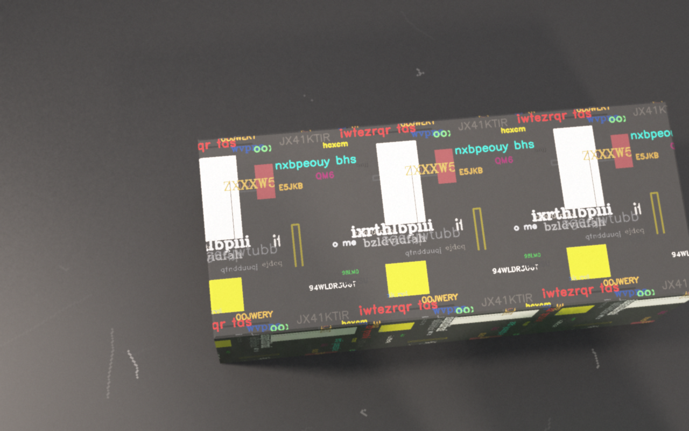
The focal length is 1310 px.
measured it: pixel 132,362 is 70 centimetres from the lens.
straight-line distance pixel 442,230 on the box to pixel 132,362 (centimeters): 18.6
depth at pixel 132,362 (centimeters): 70
